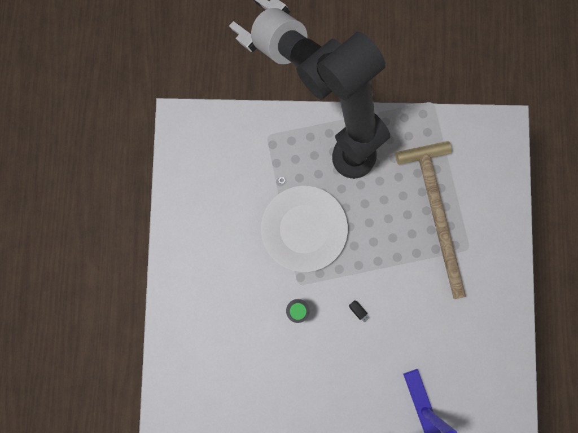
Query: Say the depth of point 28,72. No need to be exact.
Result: Around 213 cm
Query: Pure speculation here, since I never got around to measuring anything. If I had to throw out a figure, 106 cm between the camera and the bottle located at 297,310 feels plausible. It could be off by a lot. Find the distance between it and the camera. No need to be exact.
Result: Around 114 cm
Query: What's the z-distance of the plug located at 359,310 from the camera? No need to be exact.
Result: Around 124 cm
